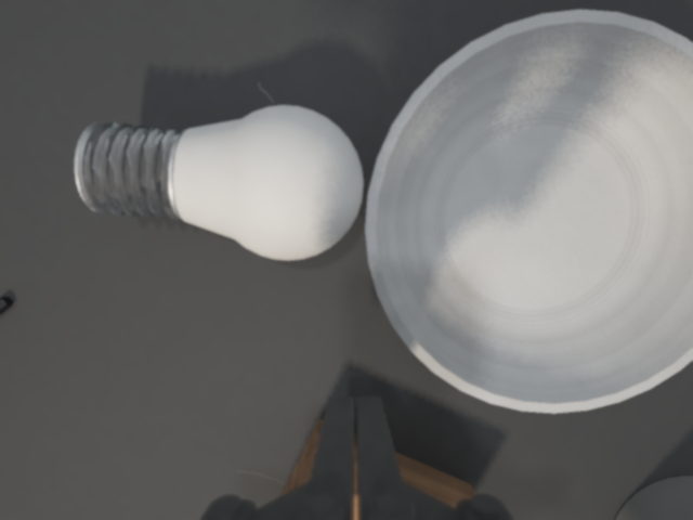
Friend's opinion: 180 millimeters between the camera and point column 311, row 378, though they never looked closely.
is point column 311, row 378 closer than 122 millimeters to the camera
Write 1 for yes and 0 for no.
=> 0
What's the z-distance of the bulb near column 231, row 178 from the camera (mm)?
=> 111 millimeters
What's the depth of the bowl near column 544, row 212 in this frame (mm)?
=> 147 millimeters
